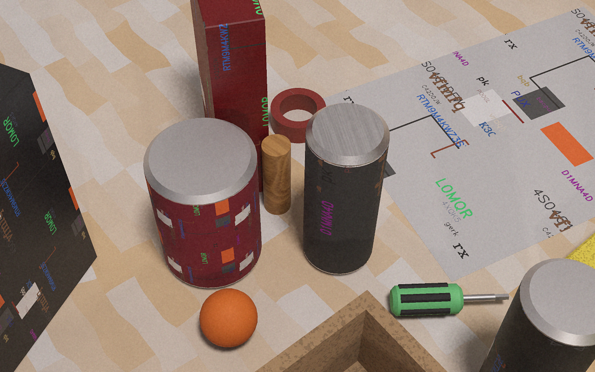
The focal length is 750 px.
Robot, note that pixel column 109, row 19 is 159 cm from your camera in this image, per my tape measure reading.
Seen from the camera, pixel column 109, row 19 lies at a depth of 159 cm.
